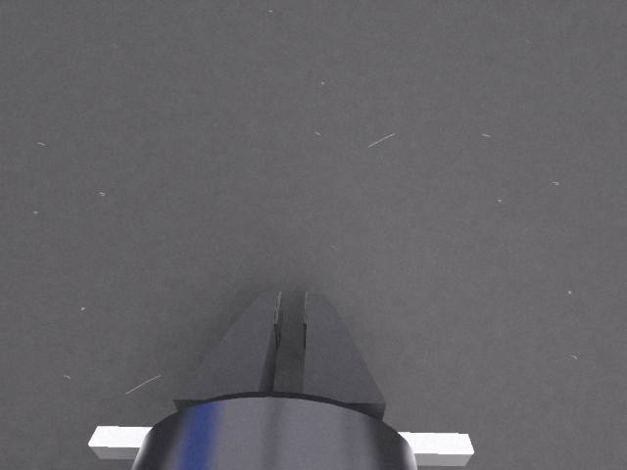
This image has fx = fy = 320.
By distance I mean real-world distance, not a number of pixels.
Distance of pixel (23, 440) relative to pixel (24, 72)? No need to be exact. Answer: 0.2 meters.
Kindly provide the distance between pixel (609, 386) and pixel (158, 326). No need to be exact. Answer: 0.23 meters.
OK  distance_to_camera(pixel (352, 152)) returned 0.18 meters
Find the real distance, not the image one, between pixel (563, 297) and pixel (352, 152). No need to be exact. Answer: 0.13 meters.
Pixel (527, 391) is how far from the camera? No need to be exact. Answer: 0.16 meters.
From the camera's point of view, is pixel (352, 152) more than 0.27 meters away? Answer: No.
